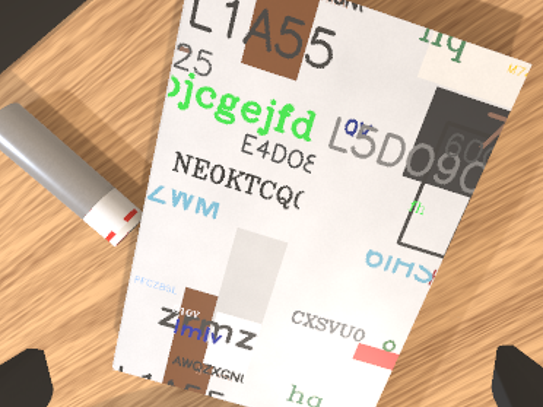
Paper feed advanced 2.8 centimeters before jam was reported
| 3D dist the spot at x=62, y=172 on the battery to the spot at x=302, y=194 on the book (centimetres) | 9.4 |
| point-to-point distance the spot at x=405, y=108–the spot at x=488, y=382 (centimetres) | 14.3 |
